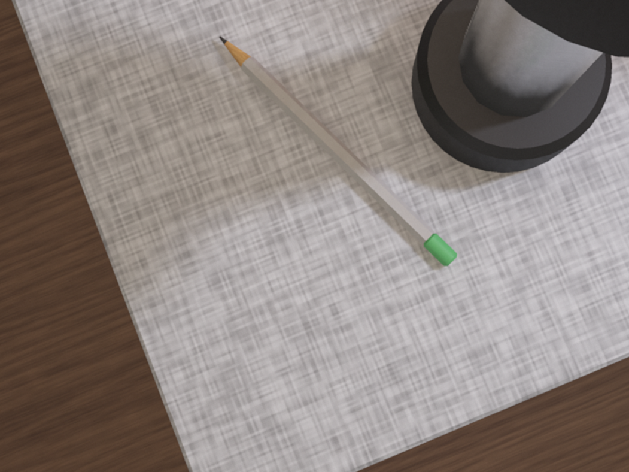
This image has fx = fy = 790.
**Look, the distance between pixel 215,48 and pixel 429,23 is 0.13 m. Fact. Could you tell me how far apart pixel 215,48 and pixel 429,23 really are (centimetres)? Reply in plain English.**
13 centimetres

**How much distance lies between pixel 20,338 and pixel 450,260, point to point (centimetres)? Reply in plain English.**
I get 114.5 centimetres.

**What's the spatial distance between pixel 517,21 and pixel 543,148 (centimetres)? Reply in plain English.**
11.7 centimetres

